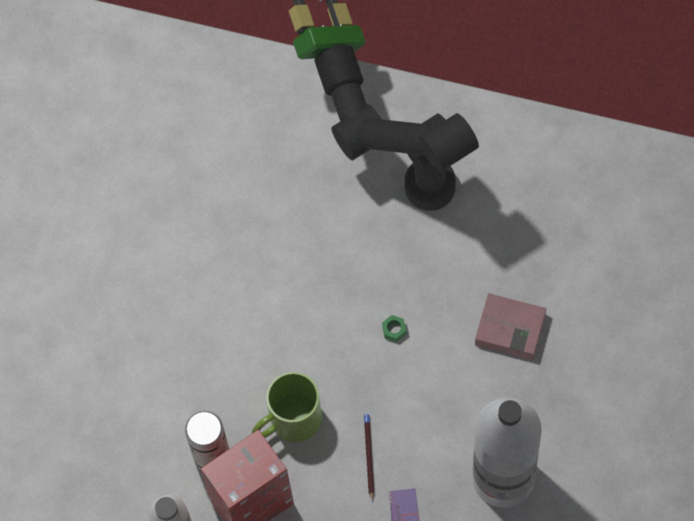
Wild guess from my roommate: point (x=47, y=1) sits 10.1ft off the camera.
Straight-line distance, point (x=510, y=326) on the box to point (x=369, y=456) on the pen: 0.9ft.
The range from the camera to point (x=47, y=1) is 12.2ft.
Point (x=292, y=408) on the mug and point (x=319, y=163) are 1.3ft apart.
